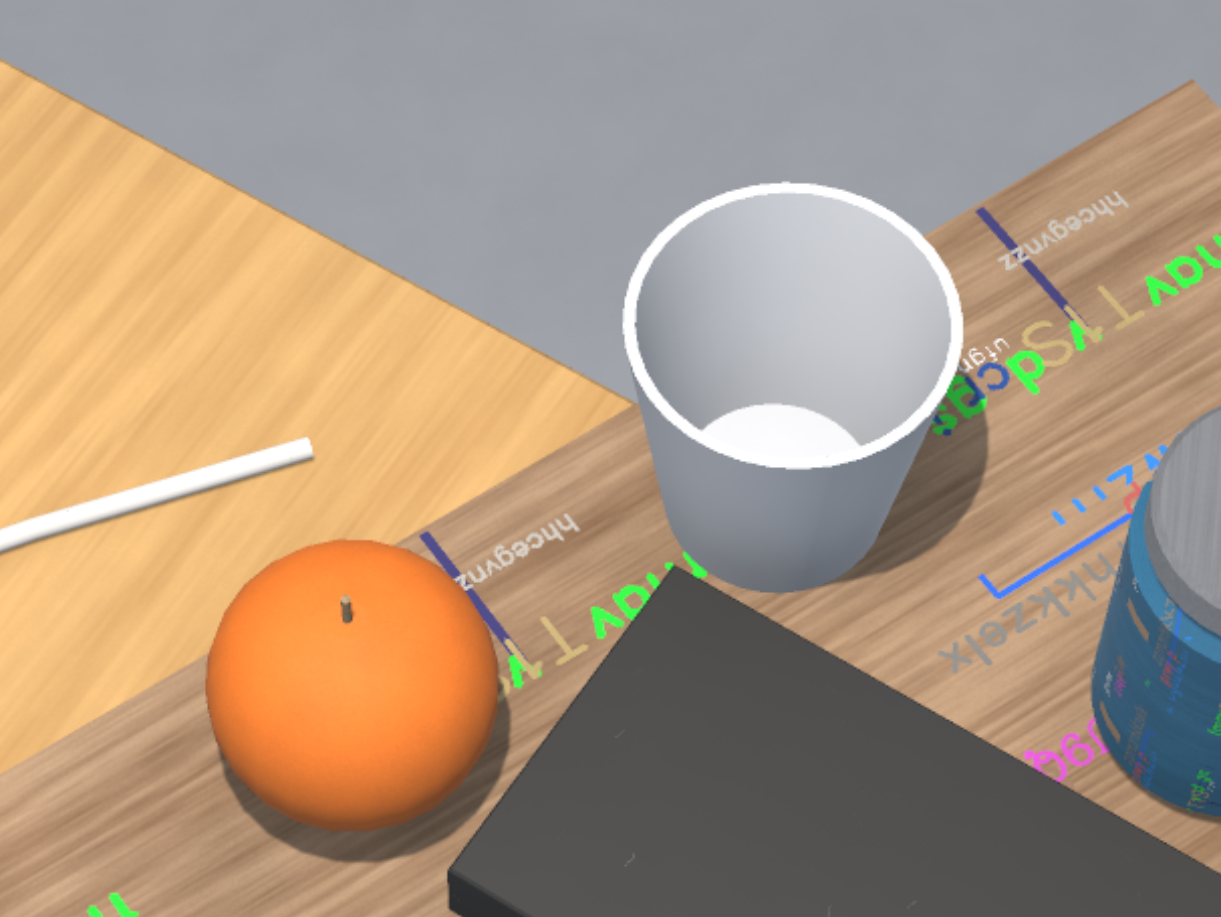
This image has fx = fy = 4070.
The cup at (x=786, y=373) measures 3.2 inches across.
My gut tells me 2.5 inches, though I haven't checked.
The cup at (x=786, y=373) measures 3.2 inches across.
